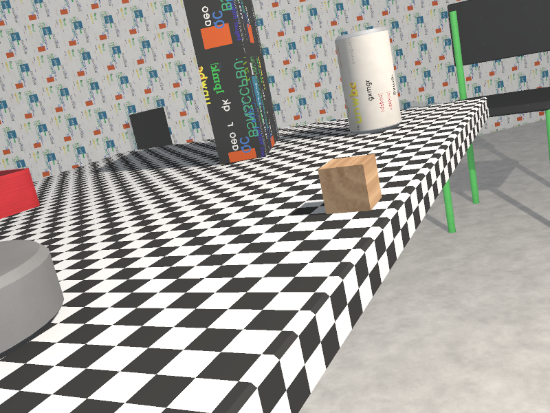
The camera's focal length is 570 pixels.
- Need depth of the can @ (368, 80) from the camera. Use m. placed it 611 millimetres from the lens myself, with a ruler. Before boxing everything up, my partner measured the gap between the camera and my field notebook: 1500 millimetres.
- 0.611m
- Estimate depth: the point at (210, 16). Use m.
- Approximately 0.586m
